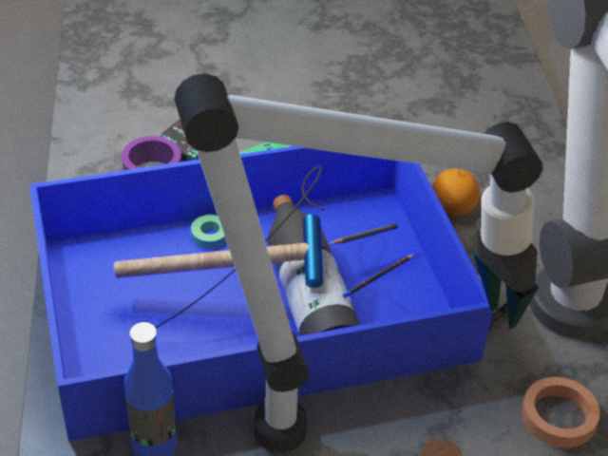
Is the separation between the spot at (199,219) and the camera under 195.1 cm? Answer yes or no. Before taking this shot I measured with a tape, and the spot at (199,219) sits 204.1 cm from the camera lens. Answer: no
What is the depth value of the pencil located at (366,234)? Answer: 195.7 cm
